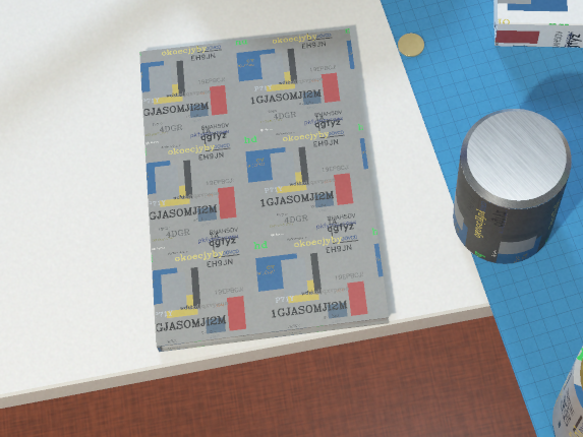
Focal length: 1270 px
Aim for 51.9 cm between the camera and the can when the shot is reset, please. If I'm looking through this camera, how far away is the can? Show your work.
Real span ≈ 7.0 cm
Edge pixels: (458, 177), (562, 195)
Apparent span = √((562 - 458)² + (195 - 177)²) = 106 px
Depth = focal length × real span / apparent span = 1270 × 7.0 / 106 = 83.9 cm
